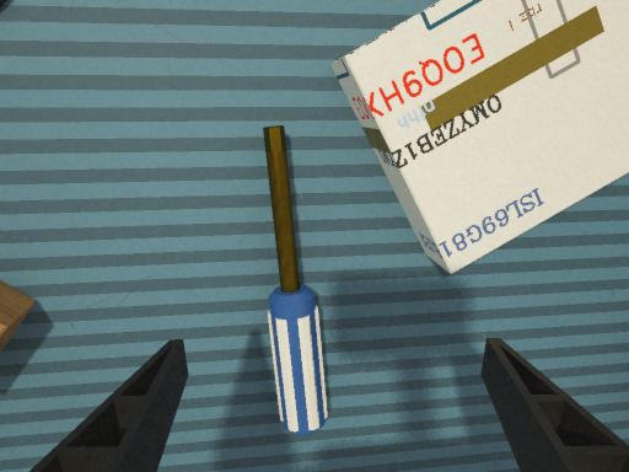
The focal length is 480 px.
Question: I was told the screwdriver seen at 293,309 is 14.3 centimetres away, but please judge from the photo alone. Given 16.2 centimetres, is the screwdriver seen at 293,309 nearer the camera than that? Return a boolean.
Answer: false

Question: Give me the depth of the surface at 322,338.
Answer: Close to 23.5 centimetres.

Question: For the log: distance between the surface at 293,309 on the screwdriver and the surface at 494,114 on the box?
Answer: Around 11.4 centimetres, point to point.

